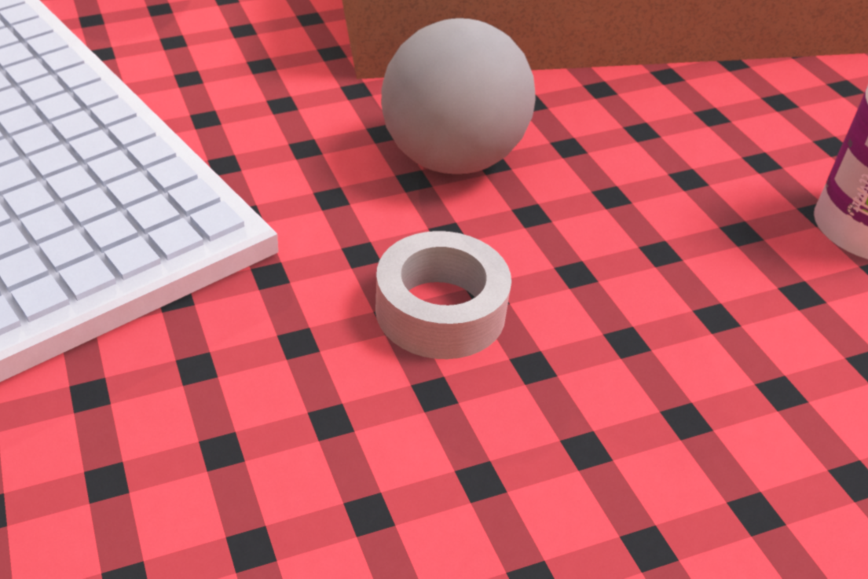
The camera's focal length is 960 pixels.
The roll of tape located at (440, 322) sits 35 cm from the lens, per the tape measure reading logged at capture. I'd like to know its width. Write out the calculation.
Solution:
Depth ≈ 35.0 cm (given)
Edge pixels: (376, 290), (508, 300)
Span in the image = sqrt((508 - 376)^2 + (300 - 290)^2) = 132 px
Real span = depth * span in the image / focal length = 35.0 * 132 / 960 = 4.8 cm
